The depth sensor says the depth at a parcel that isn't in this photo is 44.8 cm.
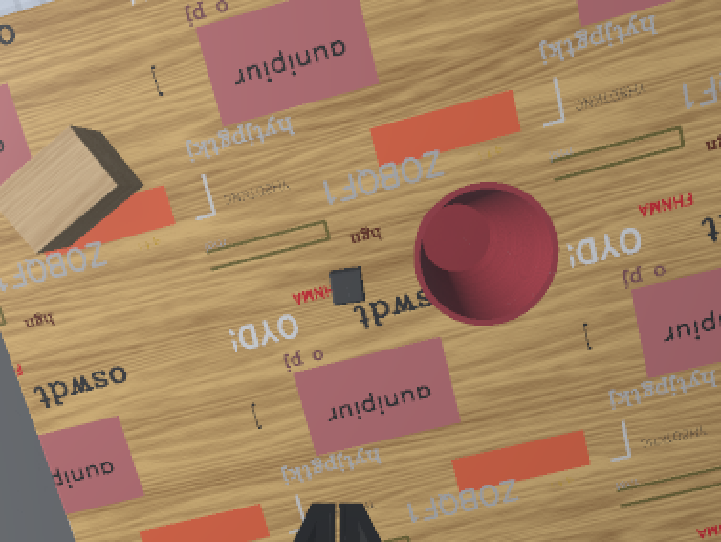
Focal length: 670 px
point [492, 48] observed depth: 39.8 cm
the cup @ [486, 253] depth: 40.7 cm
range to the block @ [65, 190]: 36.4 cm
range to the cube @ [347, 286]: 39.7 cm
